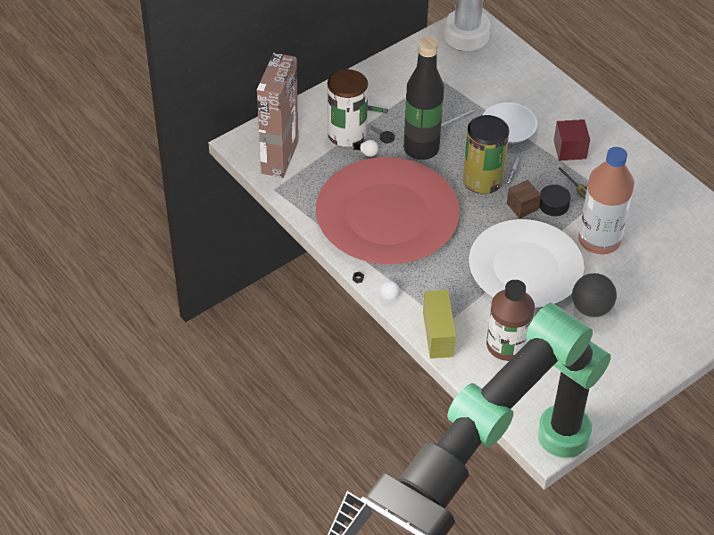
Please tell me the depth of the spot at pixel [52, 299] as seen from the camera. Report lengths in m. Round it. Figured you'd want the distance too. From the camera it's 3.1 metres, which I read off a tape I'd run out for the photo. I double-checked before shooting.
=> 3.1
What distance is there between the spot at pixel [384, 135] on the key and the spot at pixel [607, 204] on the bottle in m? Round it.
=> 0.4
